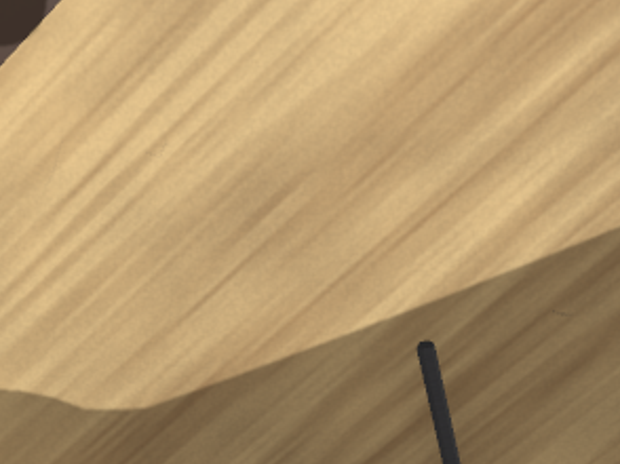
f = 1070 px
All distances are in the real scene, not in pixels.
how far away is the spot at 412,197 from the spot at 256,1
4.1cm
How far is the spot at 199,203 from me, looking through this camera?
17.1cm
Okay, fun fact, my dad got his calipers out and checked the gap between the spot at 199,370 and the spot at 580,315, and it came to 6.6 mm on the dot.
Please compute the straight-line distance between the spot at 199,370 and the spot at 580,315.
6.6 mm can't be right. It looks like about 6.6cm.
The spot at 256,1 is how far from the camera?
16.1cm
